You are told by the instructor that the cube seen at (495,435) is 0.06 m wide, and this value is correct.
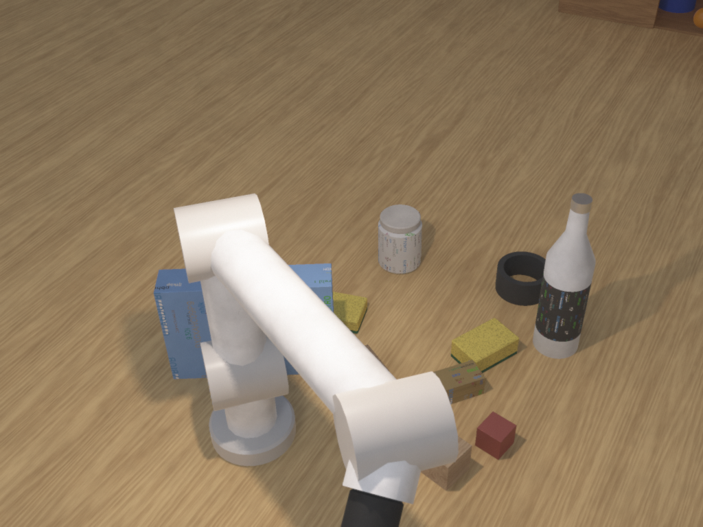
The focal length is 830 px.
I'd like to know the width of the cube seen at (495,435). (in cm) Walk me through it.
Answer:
Physical span = 6.0 cm (as stated)
There's nothing to calculate: the width is 6.0 cm.
